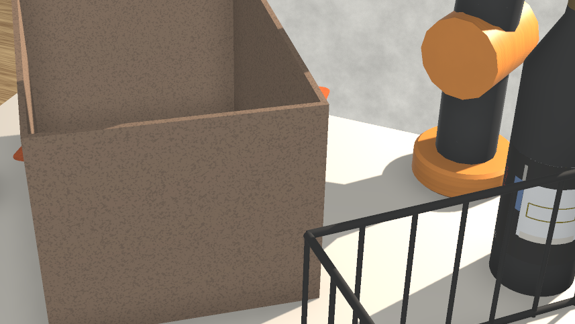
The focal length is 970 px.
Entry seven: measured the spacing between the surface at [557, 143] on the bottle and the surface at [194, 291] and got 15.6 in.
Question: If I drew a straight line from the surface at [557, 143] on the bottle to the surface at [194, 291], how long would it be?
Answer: 15.6 in.

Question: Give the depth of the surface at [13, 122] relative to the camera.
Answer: 53.2 in.

